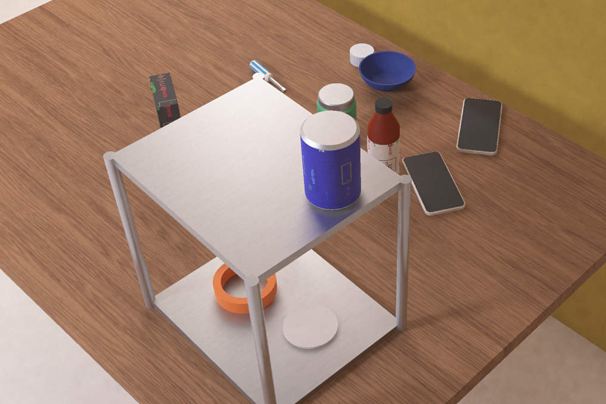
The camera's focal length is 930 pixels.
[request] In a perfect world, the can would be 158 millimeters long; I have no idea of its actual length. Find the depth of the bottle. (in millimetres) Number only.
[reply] 1605
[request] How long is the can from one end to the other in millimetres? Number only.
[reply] 125
